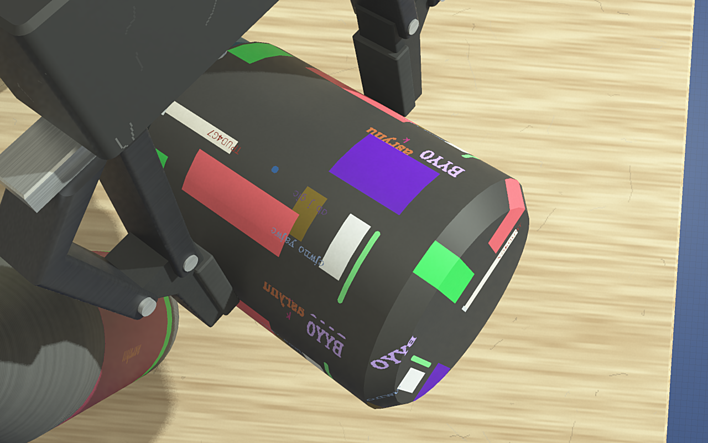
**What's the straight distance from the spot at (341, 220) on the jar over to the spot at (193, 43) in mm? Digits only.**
73

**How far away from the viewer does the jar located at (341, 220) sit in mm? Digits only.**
217

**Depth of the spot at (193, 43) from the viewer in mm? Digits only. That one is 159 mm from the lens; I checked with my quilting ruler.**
159

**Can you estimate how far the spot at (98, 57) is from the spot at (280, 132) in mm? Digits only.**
94

